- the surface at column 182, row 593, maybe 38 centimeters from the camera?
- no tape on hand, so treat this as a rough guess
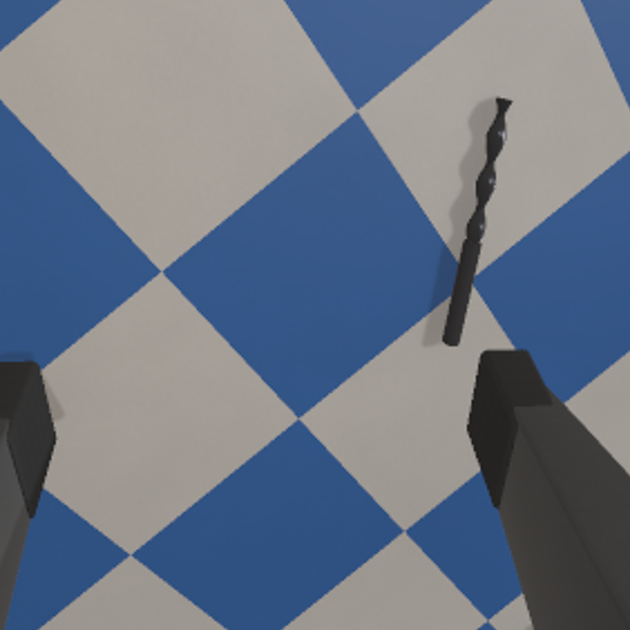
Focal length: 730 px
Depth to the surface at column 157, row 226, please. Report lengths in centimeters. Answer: 15.7
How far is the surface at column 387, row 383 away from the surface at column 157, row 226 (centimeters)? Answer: 7.8
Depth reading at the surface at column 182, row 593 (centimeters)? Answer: 20.7
